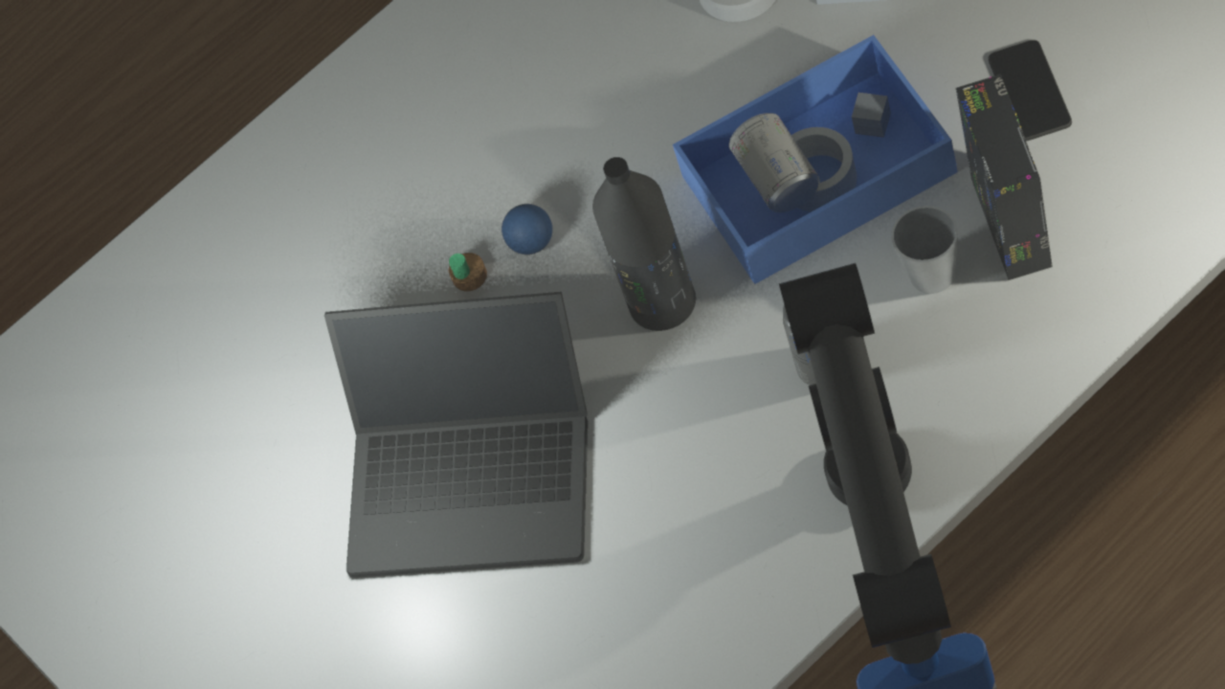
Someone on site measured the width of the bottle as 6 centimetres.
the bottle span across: 6 centimetres
